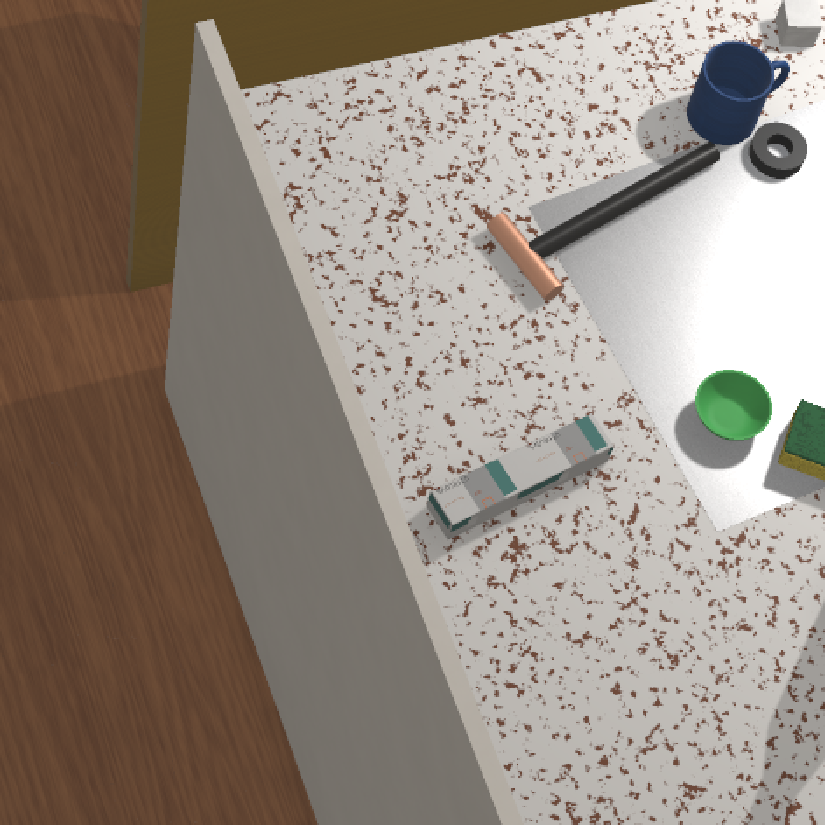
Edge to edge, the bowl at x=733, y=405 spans 0.3 feet.
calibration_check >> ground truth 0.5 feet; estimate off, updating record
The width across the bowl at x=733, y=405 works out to 0.5 feet.
